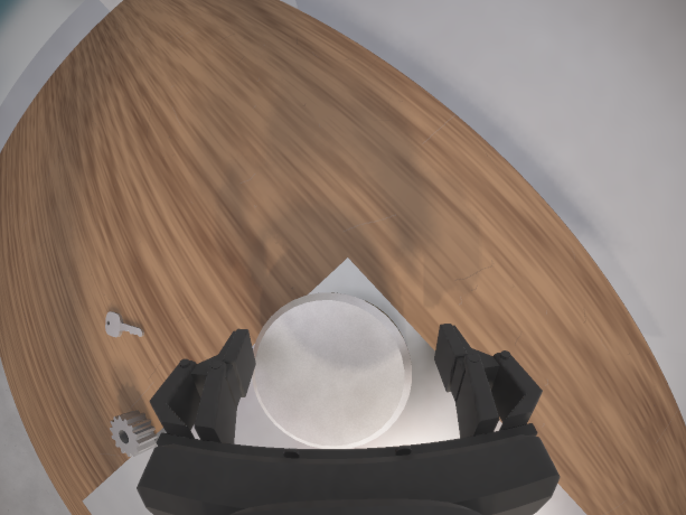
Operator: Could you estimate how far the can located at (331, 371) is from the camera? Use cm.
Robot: 14.8
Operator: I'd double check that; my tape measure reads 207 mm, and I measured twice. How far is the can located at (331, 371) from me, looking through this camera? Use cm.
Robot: 20.7
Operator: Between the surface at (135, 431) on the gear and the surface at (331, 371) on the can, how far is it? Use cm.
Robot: 23.6
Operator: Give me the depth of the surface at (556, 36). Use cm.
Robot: 31.3
